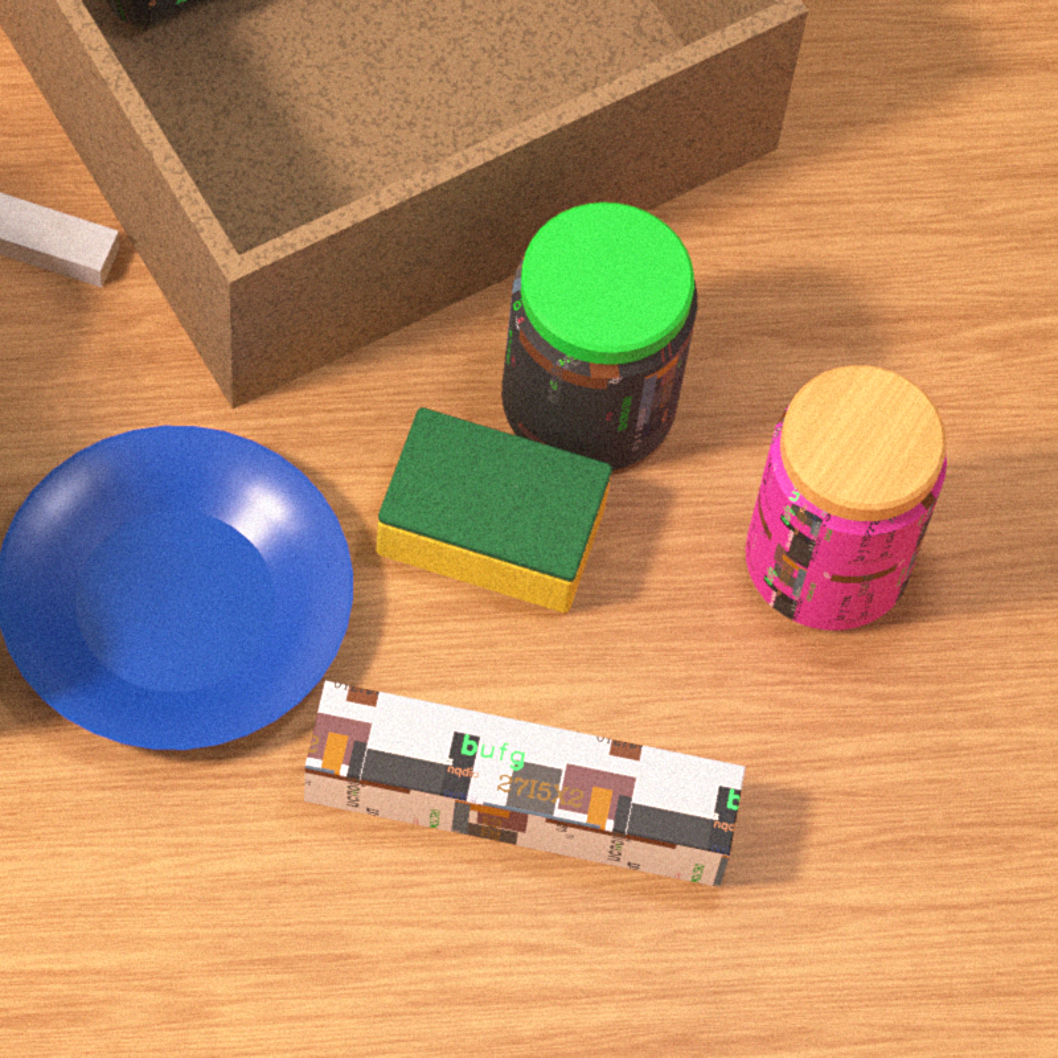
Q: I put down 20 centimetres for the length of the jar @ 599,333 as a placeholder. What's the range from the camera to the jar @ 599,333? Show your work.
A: Actual size ~ 12.0 cm
Opposite edges: (573, 452), (624, 205)
Apparent size = sqrt((624 - 573)**2 + (452 - 205)**2) = 252 px
Focal length ~ 3700 px
Distance from the camera = focal length * actual size / apparent size = 3700 * 12.0 / 252 = 176.2 cm
